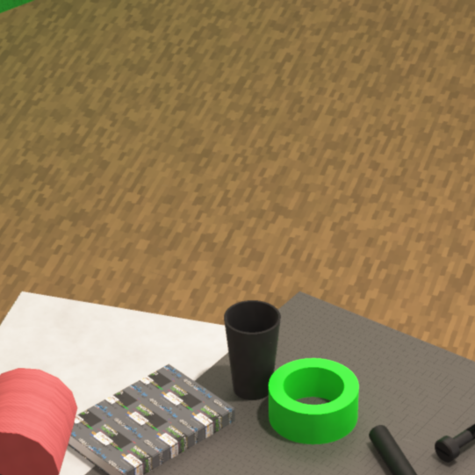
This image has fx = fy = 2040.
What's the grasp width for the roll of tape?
About 11 cm.
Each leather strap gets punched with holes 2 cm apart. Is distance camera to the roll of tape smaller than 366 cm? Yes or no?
Yes.
